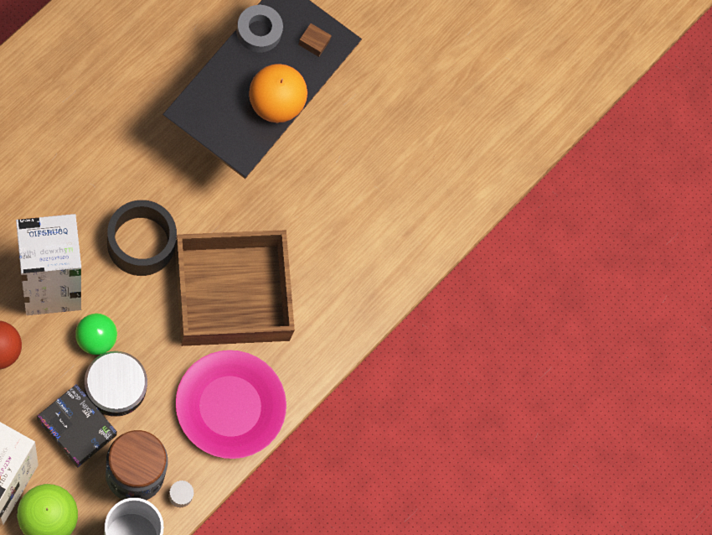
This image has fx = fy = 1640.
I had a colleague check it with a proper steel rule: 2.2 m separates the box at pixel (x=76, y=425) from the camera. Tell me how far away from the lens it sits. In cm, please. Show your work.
Distance ≈ 220.0 cm, as given
Answer: 220.0 cm
